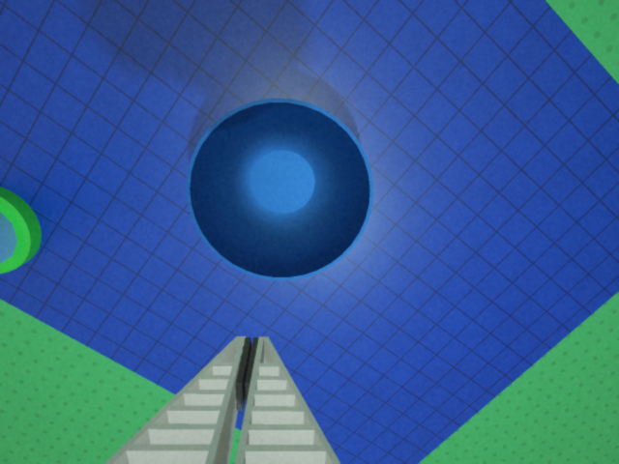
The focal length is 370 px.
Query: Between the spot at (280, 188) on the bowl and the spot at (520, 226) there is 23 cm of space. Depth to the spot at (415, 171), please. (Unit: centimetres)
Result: 33.2 cm
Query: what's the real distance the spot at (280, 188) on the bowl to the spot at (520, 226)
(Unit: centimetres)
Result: 23 cm
